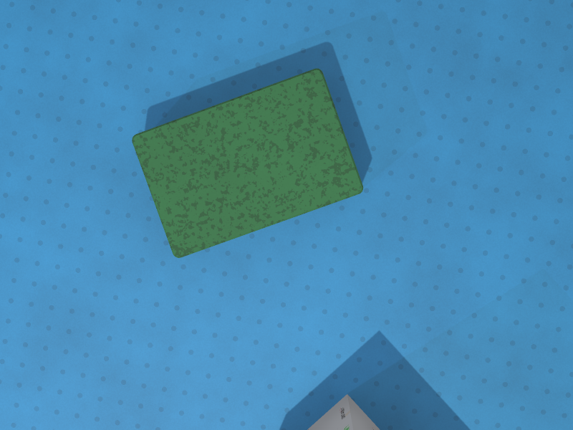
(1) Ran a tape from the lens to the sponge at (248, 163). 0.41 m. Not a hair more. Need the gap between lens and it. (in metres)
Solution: 0.41
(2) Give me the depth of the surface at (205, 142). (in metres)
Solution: 0.41
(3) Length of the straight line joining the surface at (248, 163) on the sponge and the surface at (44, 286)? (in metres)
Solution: 0.147
